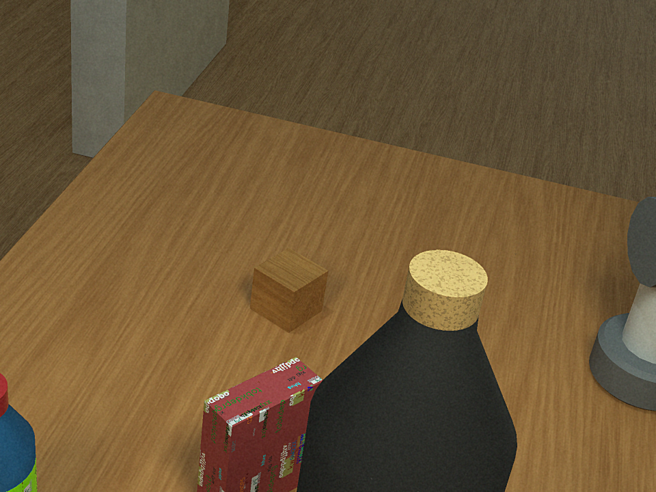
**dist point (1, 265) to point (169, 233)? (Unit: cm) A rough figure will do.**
15

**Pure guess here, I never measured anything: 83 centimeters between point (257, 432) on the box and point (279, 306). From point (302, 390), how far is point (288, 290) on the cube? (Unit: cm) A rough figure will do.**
18

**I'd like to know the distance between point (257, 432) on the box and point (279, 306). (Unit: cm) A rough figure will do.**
21

